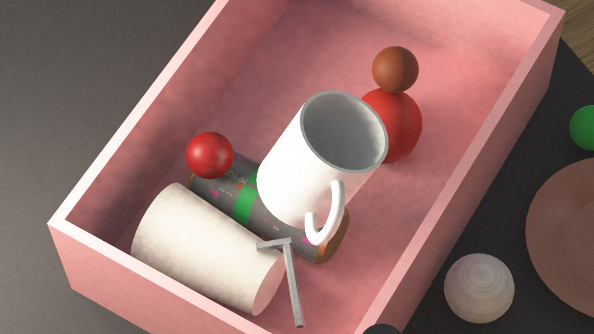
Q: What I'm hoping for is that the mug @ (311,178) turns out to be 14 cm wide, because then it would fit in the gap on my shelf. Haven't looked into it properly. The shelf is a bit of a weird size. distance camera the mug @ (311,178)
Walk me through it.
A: Physical size ≈ 7.3 cm
Opposite edges: (283, 133), (359, 188)
Size in pixels = √((359 − 283)² + (188 − 133)²) = 94 px
Focal length ≈ 1440 px
Distance = focal length × physical size / size in pixels = 1440 × 7.3 / 94 = 111.8 cm
